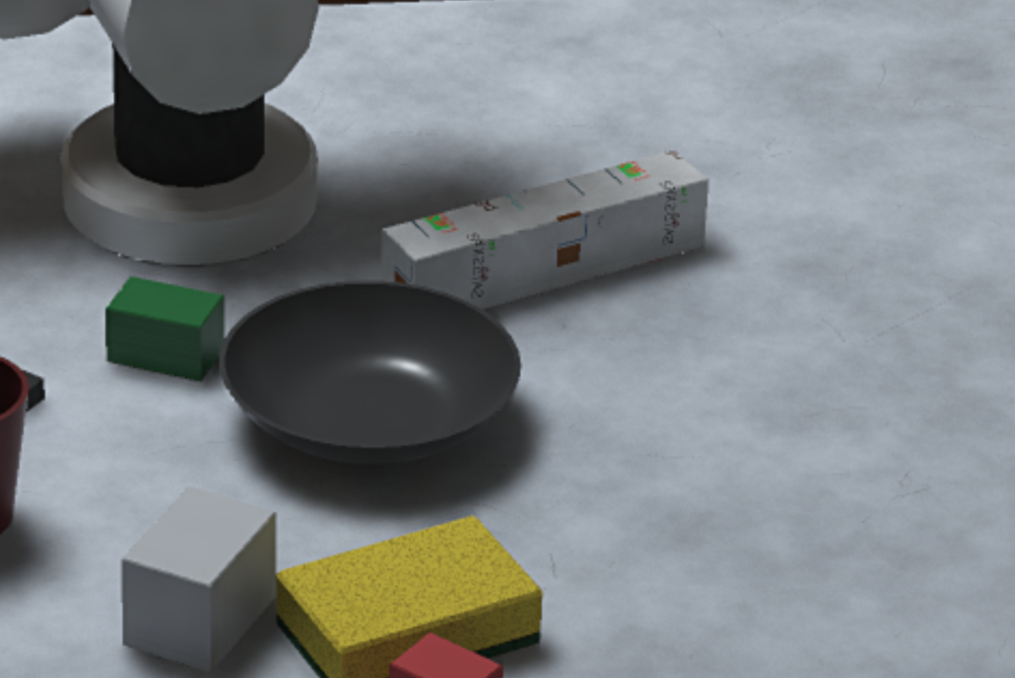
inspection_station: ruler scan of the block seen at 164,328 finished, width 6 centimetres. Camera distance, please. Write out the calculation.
True size: about 6.0 cm (as stated)
Edge pixels: (107, 316), (222, 340)
Size in the image = sqrt((222 - 107)^2 + (340 - 316)^2) = 117 px
Focal length: about 3870 px
Distance from the camera = focal length * true size / size in the image = 3870 * 6.0 / 117 = 198.5 cm
